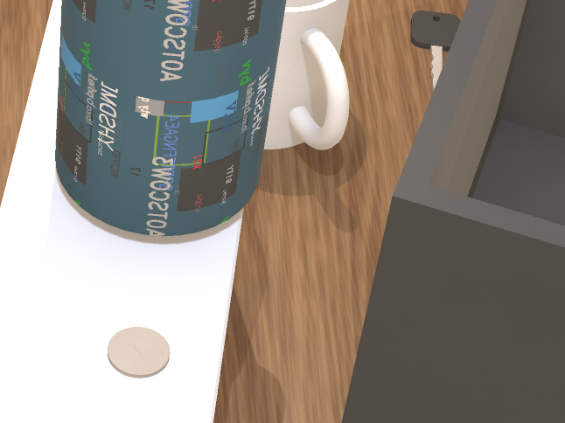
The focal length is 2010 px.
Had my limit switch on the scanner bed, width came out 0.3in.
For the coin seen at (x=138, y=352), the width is 0.8in.
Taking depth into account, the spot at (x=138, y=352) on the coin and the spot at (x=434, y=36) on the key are 15.9in apart.
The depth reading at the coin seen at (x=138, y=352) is 26in.
